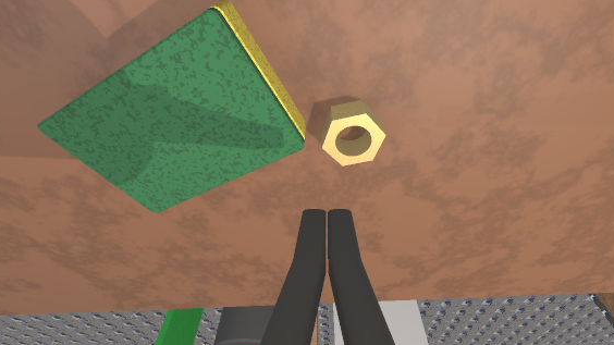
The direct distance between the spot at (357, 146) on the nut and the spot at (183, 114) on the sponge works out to 10 centimetres.
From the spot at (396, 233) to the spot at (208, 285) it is 20 centimetres.
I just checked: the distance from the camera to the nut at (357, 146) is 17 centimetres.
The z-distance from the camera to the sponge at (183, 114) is 14 centimetres.
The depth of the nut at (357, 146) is 17 centimetres.
